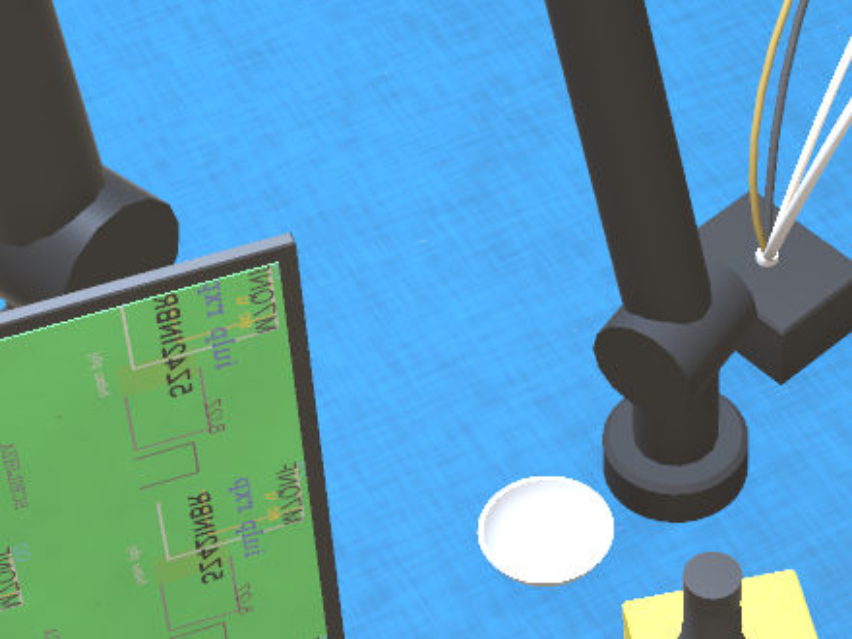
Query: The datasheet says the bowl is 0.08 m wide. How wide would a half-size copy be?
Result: 0.04 m
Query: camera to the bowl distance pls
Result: 1.97 m
